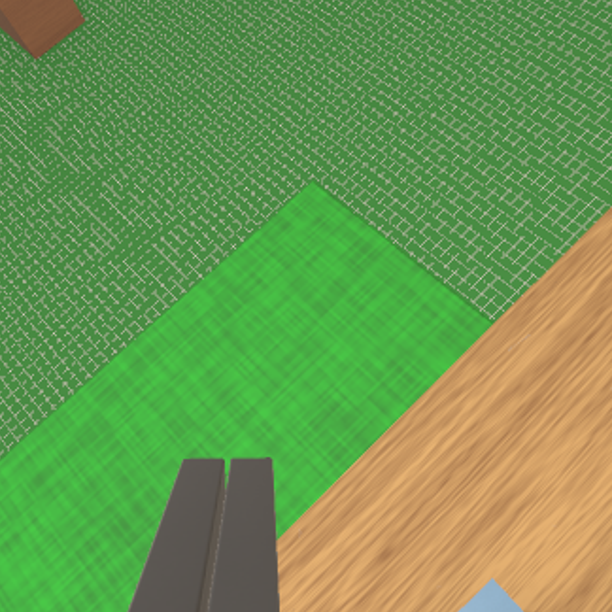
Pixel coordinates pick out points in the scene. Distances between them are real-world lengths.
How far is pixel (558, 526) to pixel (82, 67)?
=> 150.7 cm.
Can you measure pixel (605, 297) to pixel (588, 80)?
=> 105.5 cm.
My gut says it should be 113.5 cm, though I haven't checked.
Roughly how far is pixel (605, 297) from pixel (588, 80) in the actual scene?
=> 105.5 cm.
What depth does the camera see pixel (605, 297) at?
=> 47.8 cm.
